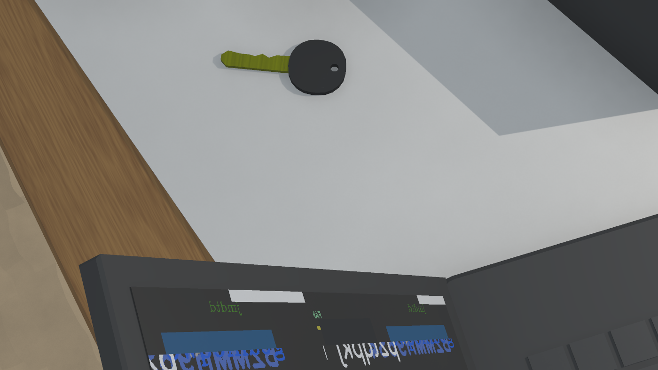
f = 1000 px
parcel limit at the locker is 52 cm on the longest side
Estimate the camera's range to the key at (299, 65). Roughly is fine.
48 cm.
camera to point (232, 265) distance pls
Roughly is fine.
31 cm.
